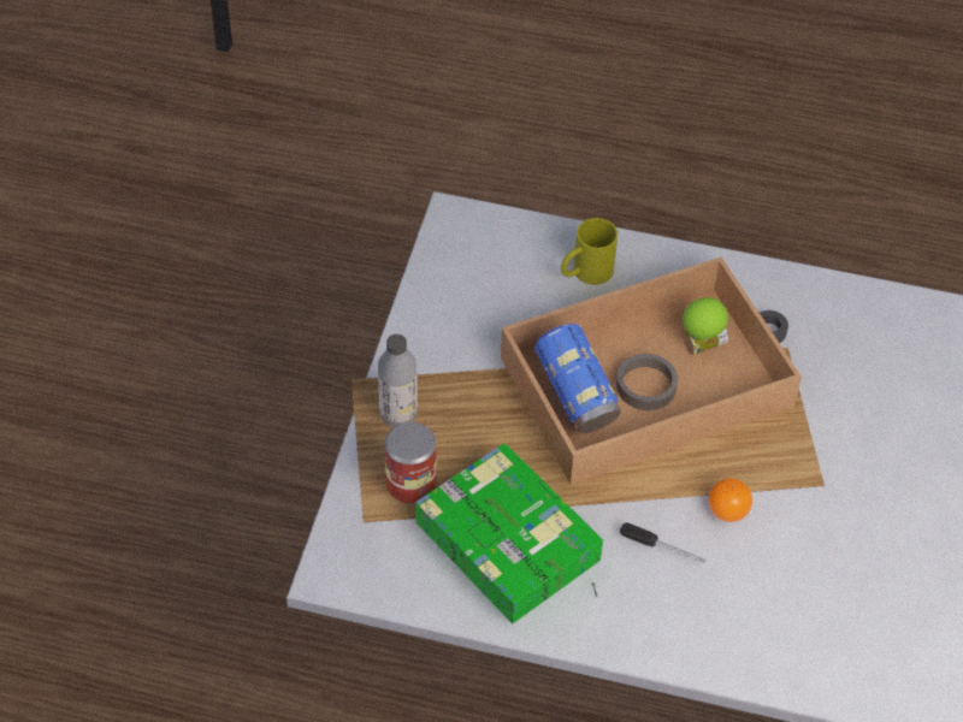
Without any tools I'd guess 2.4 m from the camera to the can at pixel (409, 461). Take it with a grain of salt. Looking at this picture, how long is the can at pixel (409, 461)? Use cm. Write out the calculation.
Distance ≈ 270.9 cm
Opposite edges: (409, 422), (409, 502)
Apparent size = 502 - 422 = 80 px
Focal length ≈ 1860 px
Real size = distance · apparent size / focal length = 270.9 · 80 / 1860 = 11.7 cm
